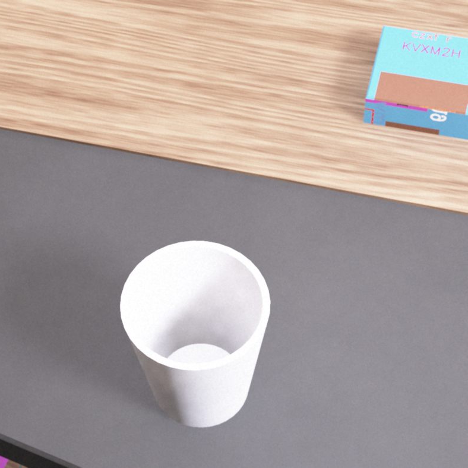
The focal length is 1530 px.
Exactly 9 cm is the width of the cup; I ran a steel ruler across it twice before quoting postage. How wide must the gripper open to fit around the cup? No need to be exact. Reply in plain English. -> Based on your figure, 9 cm.
